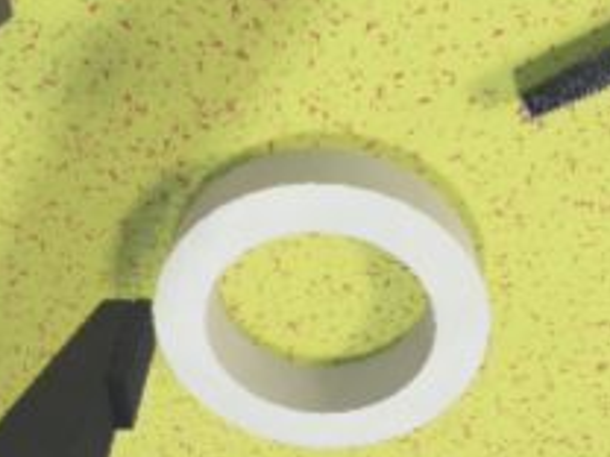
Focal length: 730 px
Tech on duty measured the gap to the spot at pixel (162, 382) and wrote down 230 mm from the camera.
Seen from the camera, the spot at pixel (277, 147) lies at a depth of 185 mm.
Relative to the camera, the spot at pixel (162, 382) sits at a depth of 230 mm.
